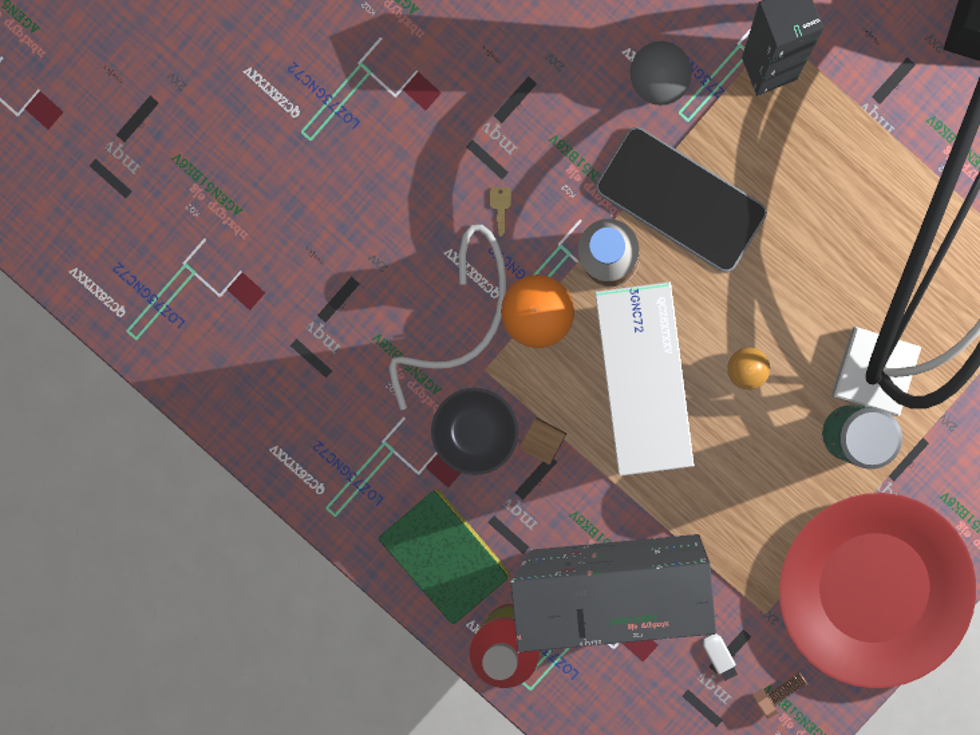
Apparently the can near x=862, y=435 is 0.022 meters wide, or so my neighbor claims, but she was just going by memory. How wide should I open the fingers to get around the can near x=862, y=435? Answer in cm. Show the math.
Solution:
Depth ≈ 121.9 cm
Edges: (852, 464), (871, 407)
Size in pixels = √((871 − 852)² + (464 − 407)²) = 60 px
Focal length ≈ 1430 px
Actual size = depth × size in pixels ÷ focal length = 121.9 × 60 ÷ 1430 = 5.1 cm
